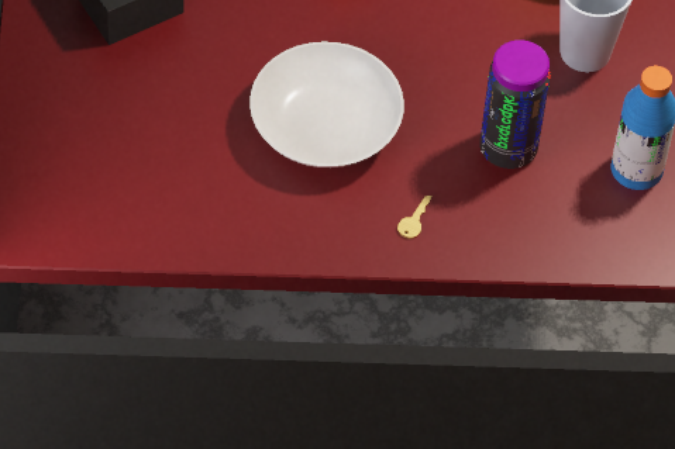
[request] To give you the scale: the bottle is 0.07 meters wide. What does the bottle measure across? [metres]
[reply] 0.07 meters
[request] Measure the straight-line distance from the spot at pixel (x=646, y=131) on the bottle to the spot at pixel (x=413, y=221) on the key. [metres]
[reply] about 0.34 meters
